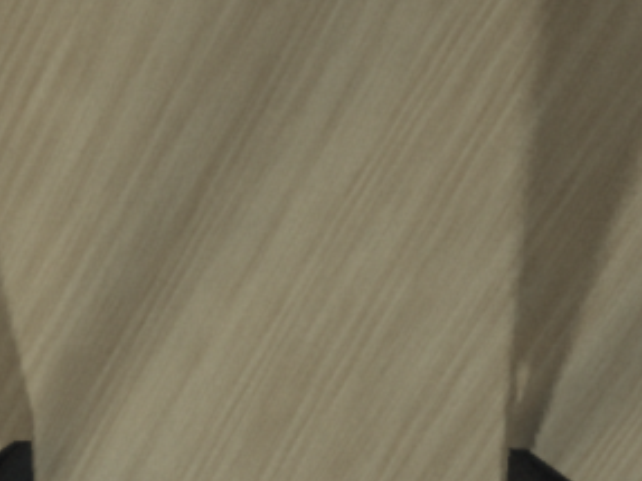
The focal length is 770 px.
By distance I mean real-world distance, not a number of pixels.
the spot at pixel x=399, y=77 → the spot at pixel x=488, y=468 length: 8 cm
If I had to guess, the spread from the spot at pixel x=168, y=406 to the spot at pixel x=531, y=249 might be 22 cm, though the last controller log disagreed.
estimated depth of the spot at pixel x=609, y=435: 15 cm
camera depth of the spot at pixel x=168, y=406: 15 cm
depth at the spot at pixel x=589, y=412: 15 cm
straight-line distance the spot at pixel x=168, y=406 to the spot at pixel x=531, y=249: 7 cm
